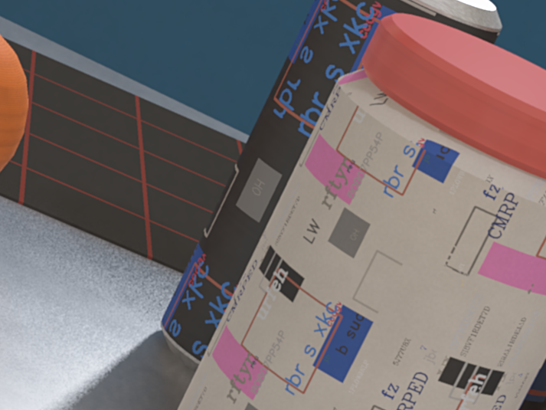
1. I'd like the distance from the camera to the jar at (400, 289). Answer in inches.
Approximately 23.6 inches.
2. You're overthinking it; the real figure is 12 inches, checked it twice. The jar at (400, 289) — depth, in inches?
12 inches.
